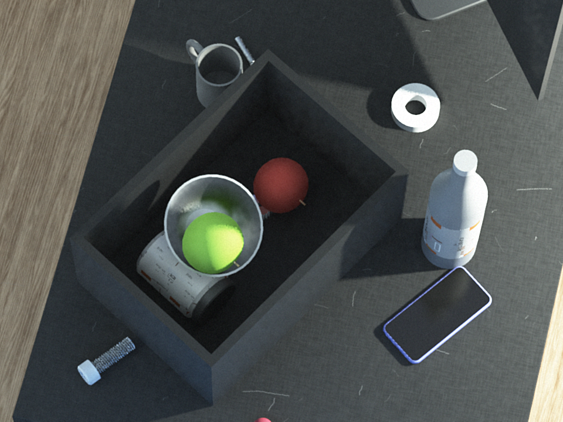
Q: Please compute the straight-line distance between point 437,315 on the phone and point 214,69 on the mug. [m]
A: Around 0.48 metres, point to point.
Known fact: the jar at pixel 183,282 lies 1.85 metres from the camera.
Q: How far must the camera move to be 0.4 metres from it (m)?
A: That comes to 1.45 metres.
